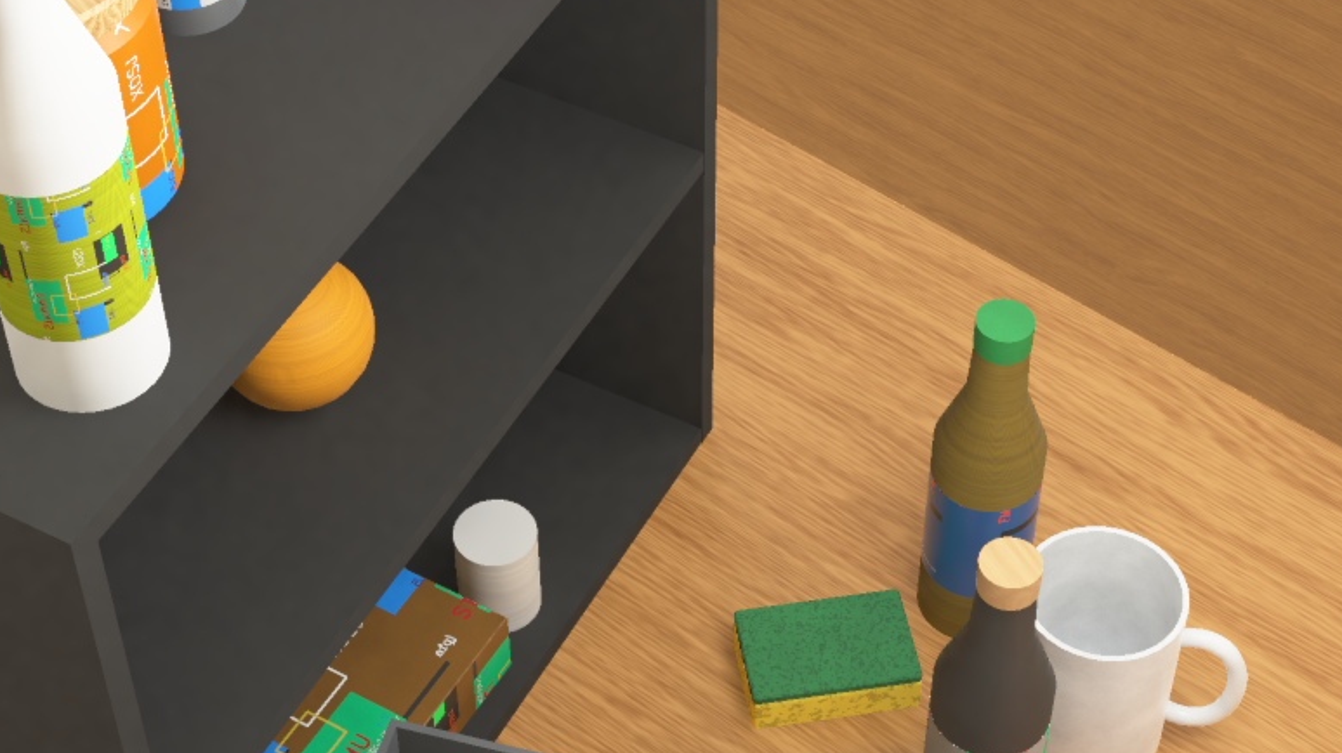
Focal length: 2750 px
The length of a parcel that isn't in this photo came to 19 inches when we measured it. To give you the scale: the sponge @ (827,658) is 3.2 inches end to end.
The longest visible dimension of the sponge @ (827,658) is 3.2 inches.
